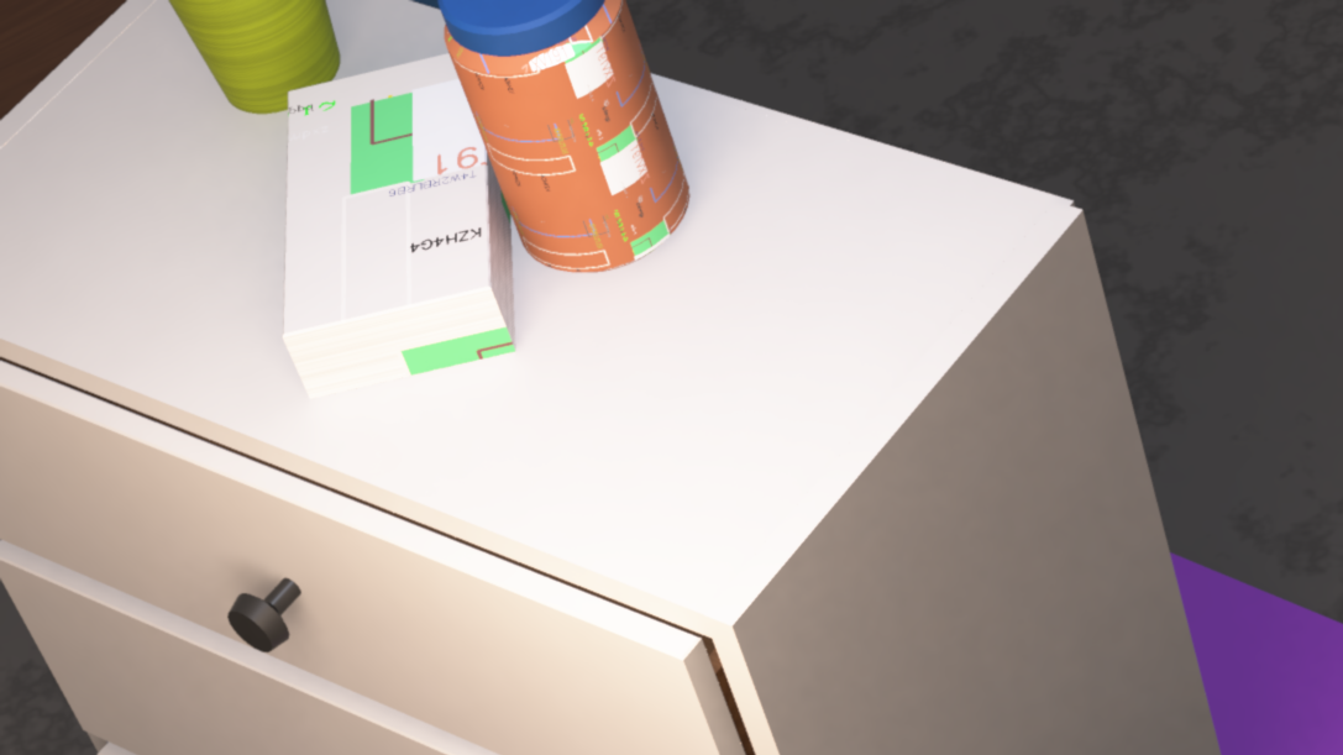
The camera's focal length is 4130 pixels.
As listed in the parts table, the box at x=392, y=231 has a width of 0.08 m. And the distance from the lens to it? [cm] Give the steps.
Physical size ≈ 8.0 cm (given)
Endpoints: (284, 248), (503, 197)
Size in the image = √((503 − 284)² + (248 − 197)²) = 225 px
Distance from the camera = focal length × physical size / size in the image = 4130 × 8.0 / 225 = 146.8 cm
